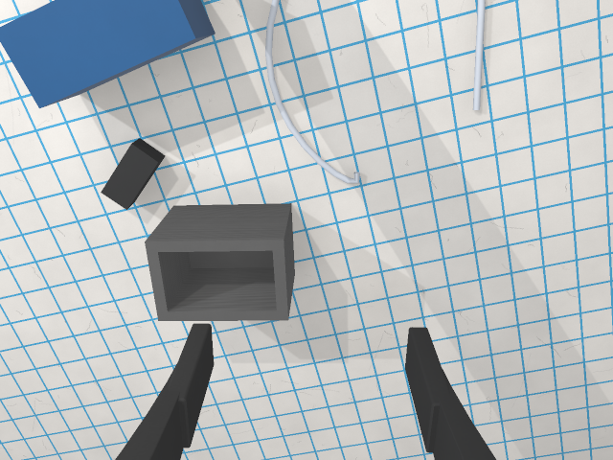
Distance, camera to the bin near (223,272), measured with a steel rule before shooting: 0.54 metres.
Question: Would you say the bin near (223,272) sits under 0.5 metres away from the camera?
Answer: No.

